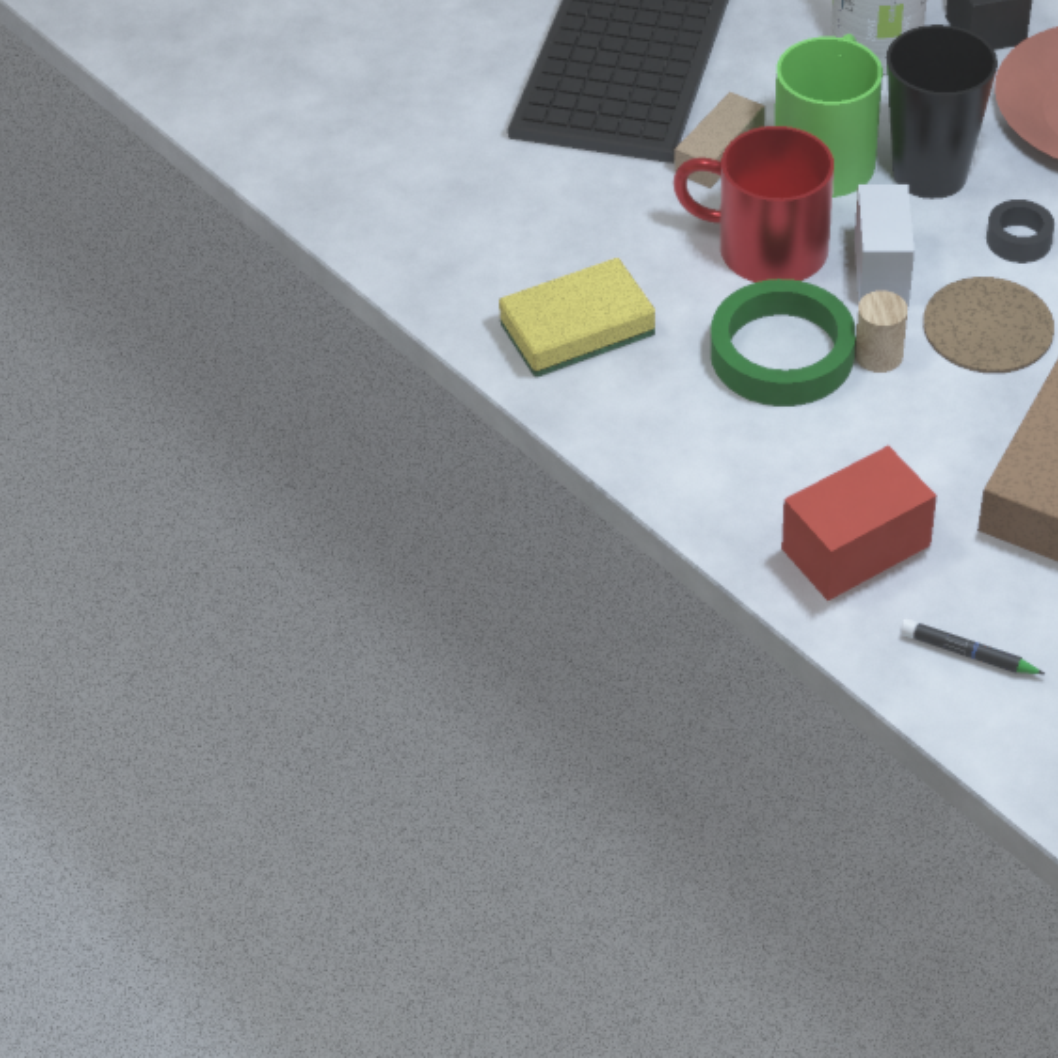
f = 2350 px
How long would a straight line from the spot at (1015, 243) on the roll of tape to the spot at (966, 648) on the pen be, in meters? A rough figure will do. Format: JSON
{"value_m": 0.4}

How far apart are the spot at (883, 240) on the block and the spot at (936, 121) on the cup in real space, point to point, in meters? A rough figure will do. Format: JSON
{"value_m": 0.1}

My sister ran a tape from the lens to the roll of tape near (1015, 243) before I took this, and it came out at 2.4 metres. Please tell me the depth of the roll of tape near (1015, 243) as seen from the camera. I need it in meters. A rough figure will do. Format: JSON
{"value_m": 2.4}

